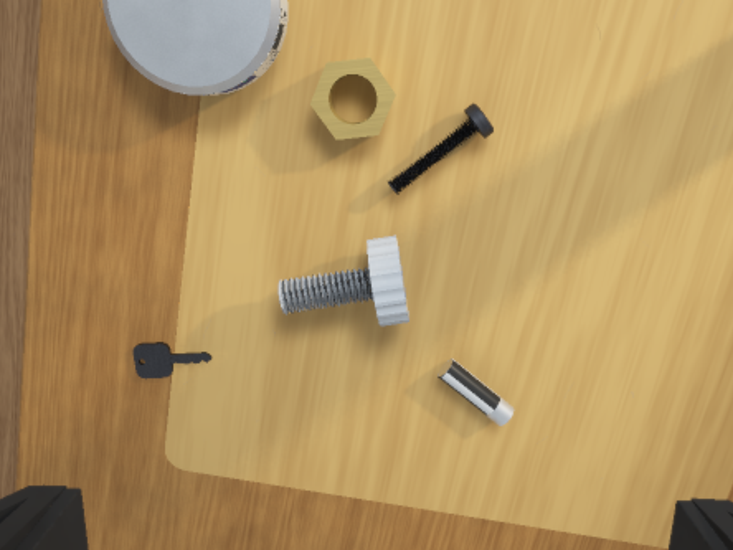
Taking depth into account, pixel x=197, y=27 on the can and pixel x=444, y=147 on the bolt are 136 mm apart.
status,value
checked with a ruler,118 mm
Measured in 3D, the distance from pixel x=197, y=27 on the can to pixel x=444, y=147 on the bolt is 118 mm.
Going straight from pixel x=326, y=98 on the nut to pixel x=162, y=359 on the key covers 159 mm.
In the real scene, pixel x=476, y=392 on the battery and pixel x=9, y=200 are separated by 1001 mm, point to point.
